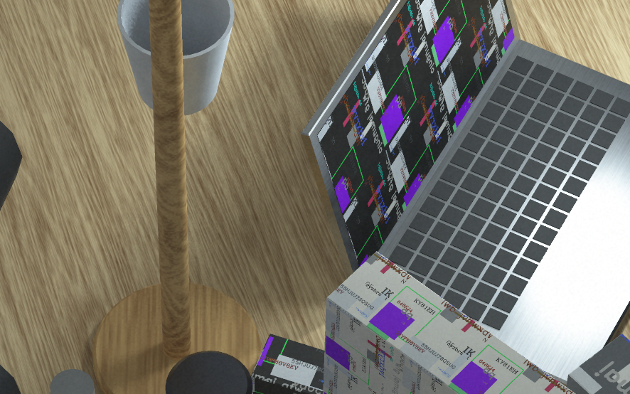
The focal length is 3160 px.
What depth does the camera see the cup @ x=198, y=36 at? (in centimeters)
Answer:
236 centimetres
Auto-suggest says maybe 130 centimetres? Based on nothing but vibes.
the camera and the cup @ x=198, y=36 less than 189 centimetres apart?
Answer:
no
